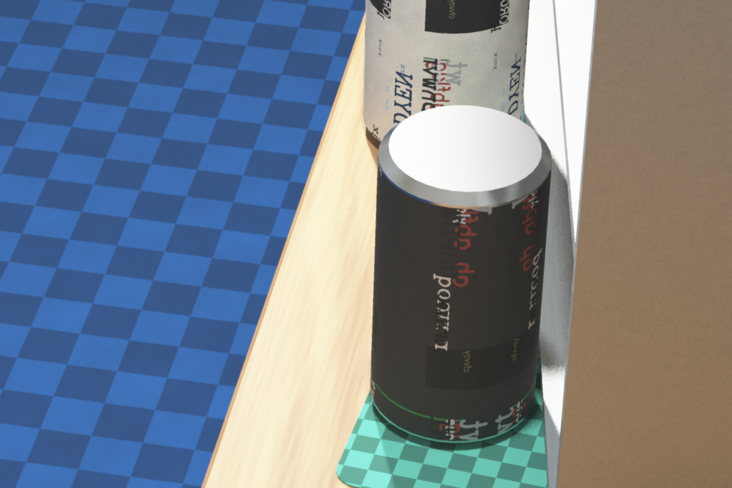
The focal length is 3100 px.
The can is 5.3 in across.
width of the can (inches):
5.3
